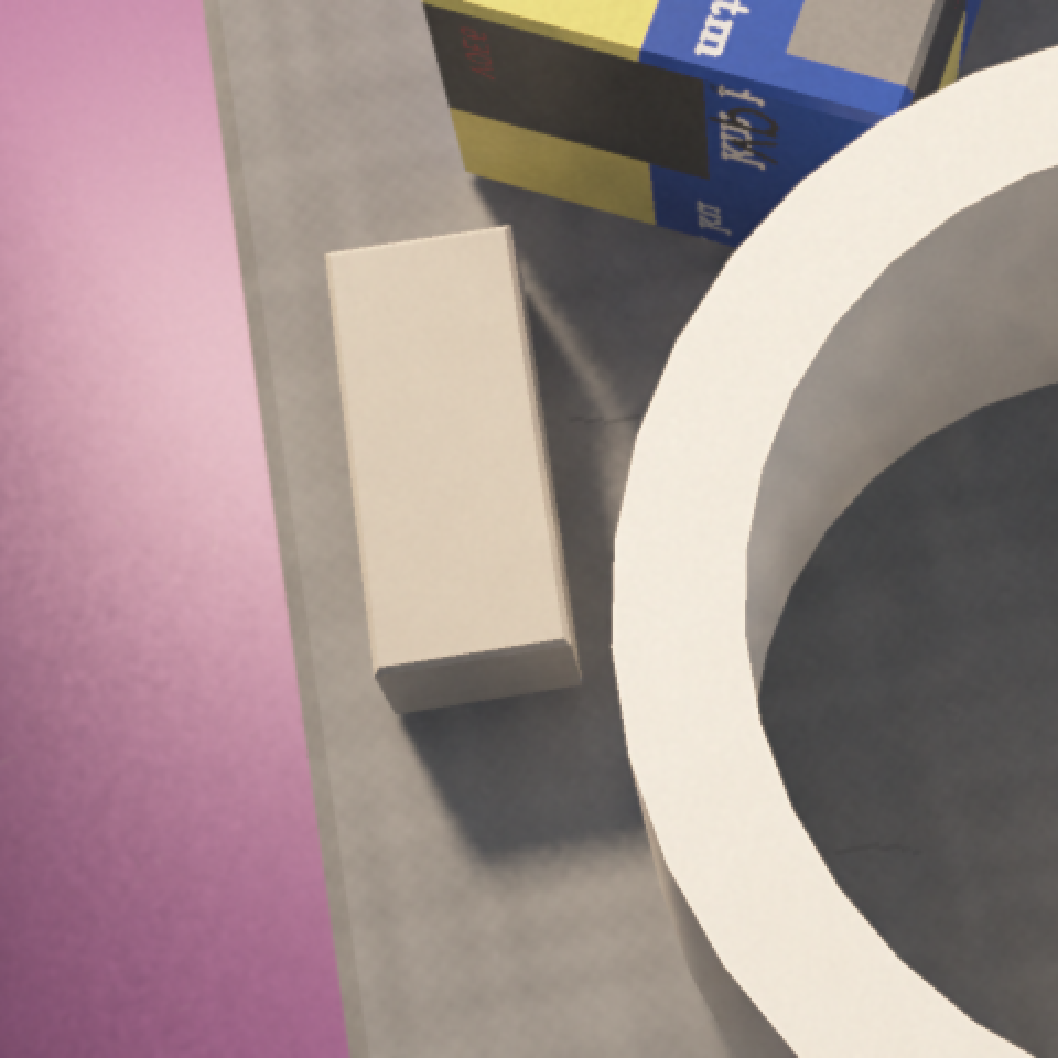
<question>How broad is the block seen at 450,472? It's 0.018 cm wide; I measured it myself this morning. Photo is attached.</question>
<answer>0.018 cm can't be right. It looks like about 0.018 meters.</answer>
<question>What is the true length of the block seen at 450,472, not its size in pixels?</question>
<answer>approx. 0.043 meters</answer>
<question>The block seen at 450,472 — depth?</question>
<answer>approx. 0.226 meters</answer>
